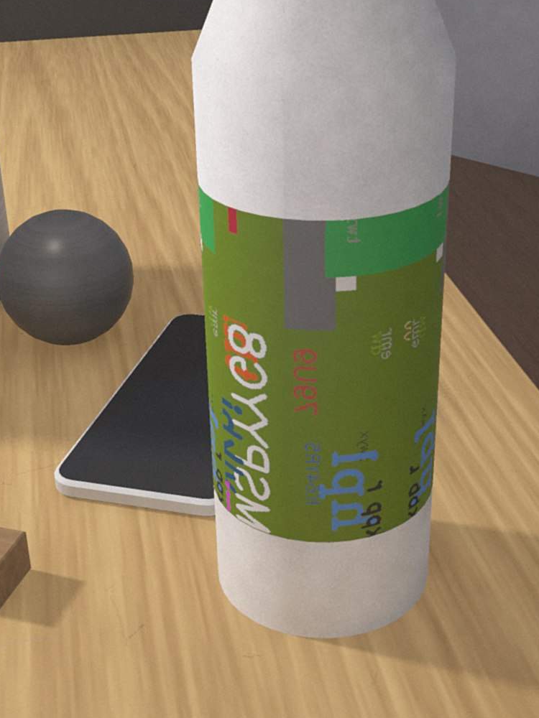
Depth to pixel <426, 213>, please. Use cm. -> Depth: 33.2 centimeters.
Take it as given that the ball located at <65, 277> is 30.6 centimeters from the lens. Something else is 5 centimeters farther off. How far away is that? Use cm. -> It works out to 35.6 centimeters.
